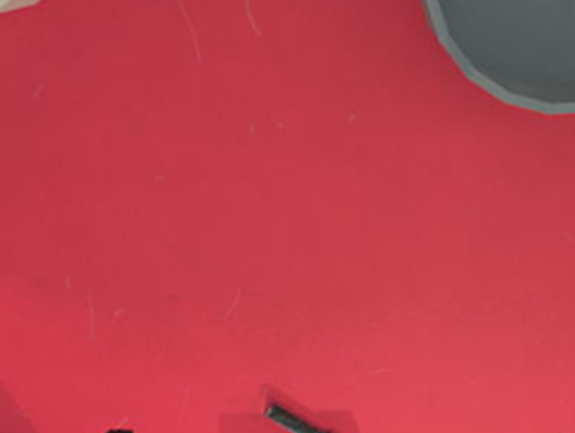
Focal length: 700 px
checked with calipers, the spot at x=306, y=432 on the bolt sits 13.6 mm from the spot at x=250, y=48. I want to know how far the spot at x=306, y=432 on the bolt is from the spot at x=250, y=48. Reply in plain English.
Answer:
I think there's been a mix-up: it looks like 13.6 cm, not 13.6 mm.
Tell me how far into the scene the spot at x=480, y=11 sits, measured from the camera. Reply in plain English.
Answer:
Approximately 19.5 cm.
